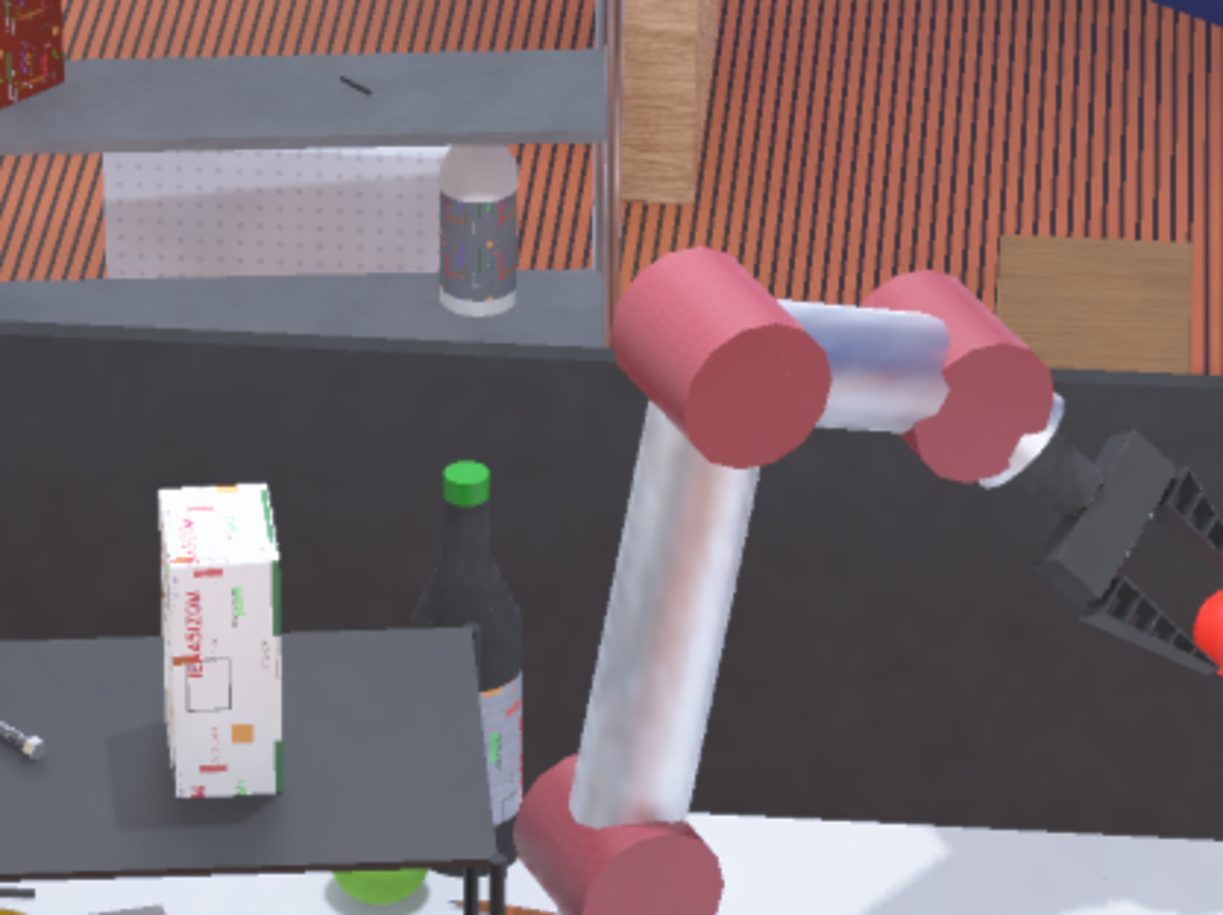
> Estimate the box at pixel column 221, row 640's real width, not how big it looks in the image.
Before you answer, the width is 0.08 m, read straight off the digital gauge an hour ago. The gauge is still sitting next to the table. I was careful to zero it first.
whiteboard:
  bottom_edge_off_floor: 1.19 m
0.08 m
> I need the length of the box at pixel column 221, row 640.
0.22 m
